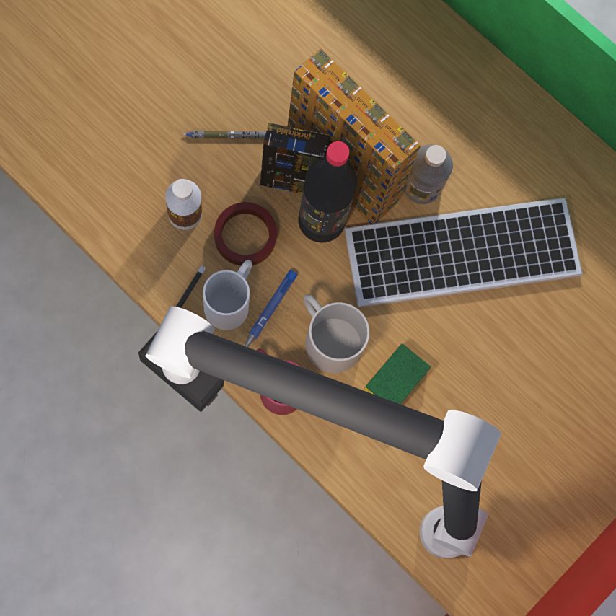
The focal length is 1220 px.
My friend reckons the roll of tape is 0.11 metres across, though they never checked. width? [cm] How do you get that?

Depth ≈ 193.7 cm
Opposite edges: (214, 234), (276, 234)
Span in the image = 276 - 214 = 62 px
Actual span = depth · span in the image / focal length = 193.7 · 62 / 1220 = 9.8 cm
